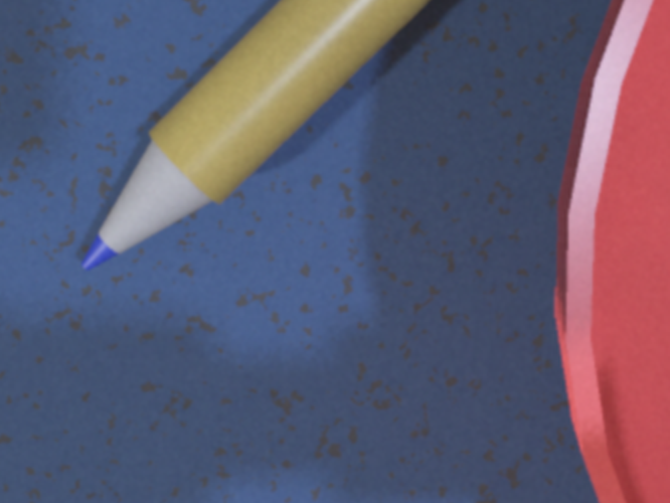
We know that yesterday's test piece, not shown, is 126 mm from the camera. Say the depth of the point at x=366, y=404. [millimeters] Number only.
175
